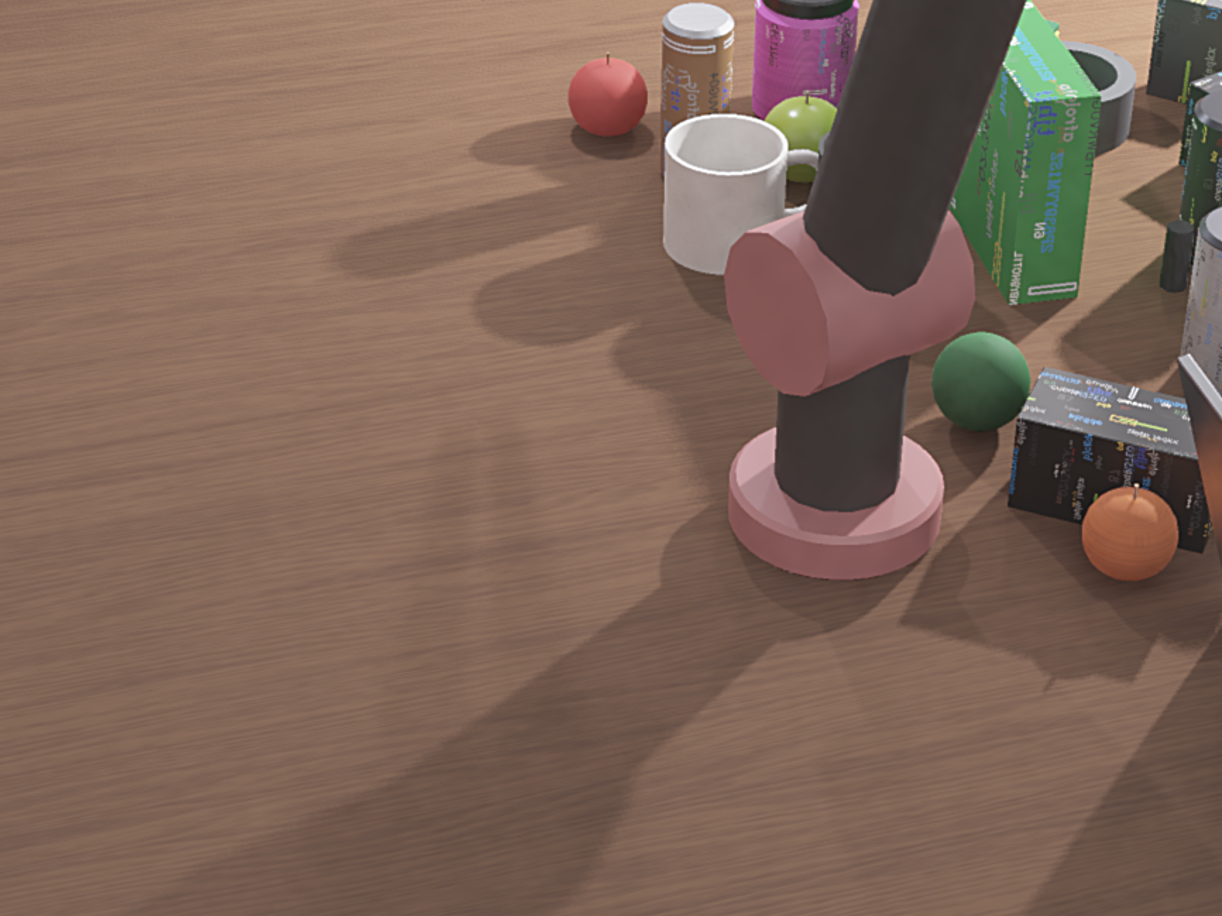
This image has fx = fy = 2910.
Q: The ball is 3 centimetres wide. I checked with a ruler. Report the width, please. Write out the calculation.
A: Physical size = 3.0 cm, as given
No estimate is needed, so the answer is 3.0 cm.
